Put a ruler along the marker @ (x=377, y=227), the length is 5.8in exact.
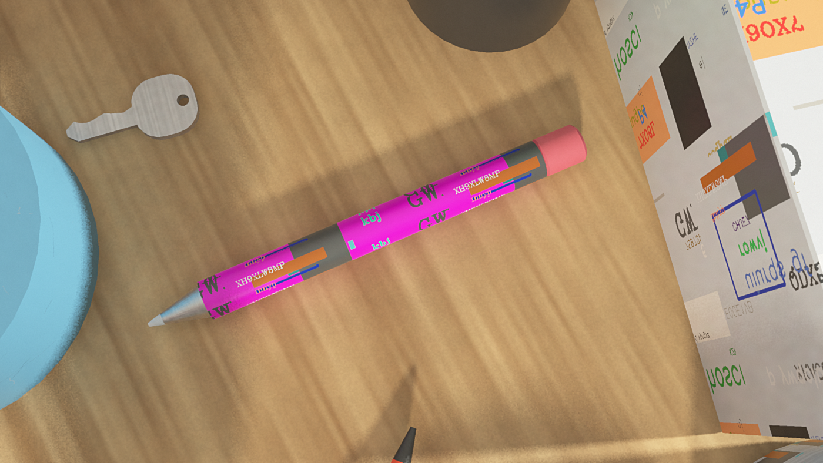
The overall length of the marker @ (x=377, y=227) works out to 5.8in.
